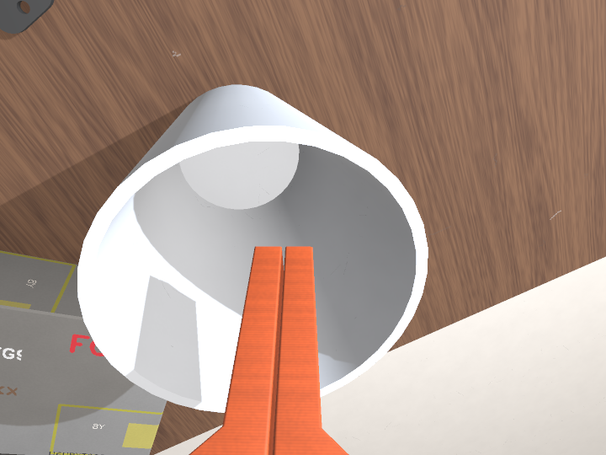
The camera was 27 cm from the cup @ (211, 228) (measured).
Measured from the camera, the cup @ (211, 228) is 27 cm away.
